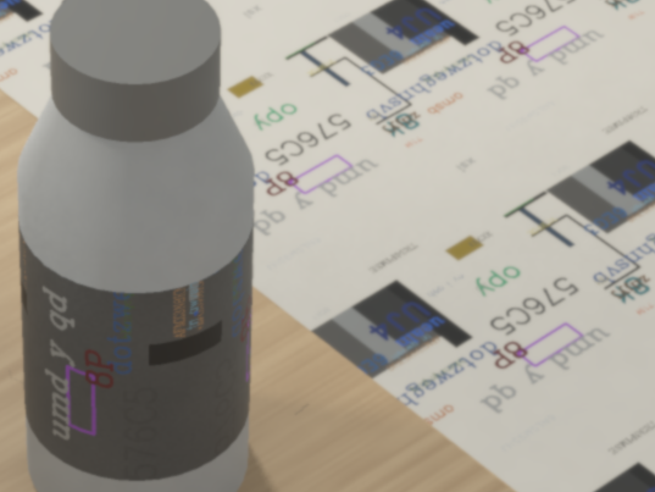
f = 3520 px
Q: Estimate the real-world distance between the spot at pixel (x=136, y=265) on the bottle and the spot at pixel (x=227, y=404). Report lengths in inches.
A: about 1.8 inches
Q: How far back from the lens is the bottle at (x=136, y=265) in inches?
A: about 24.4 inches
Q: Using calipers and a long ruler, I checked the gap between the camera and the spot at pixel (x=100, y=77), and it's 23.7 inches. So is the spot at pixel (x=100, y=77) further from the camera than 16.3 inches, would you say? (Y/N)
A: Y
